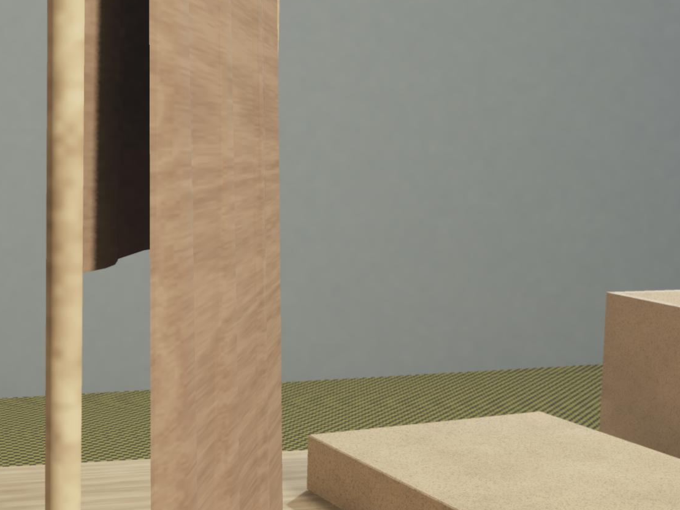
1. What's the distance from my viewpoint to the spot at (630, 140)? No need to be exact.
465 centimeters
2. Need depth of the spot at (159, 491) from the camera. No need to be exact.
25 centimeters
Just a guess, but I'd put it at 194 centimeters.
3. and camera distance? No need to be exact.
25 centimeters
